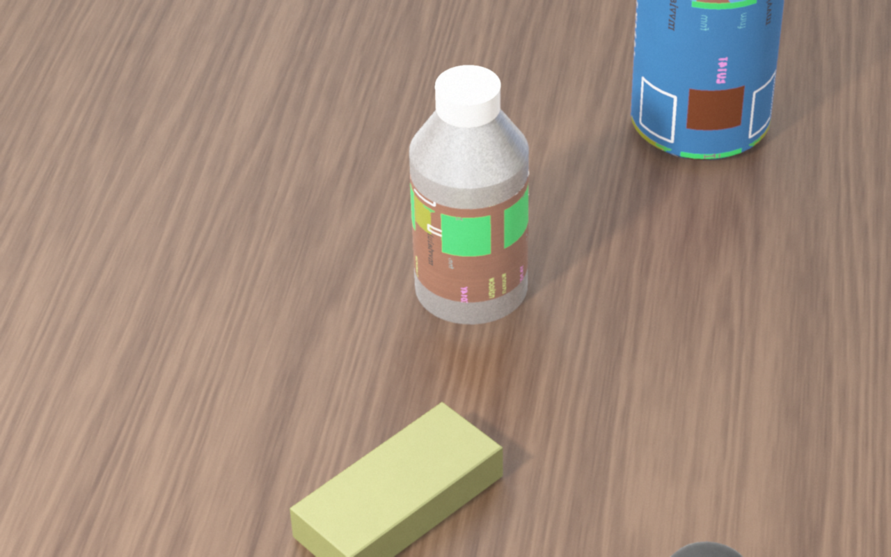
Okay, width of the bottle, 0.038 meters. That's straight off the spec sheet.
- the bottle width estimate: 0.038 meters.
